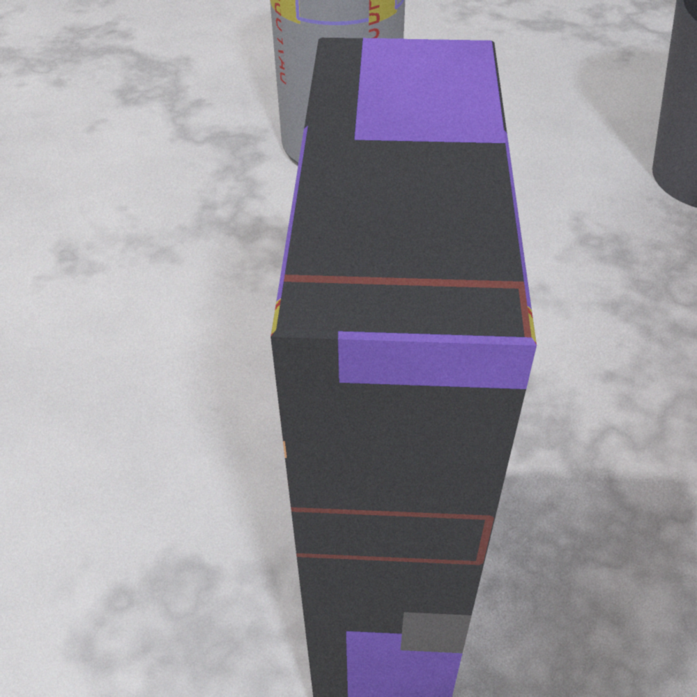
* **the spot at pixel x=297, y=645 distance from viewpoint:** 10.4 inches.
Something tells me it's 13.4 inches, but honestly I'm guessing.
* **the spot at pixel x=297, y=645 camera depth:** 10.4 inches.
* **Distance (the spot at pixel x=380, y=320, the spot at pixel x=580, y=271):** 11.3 inches.
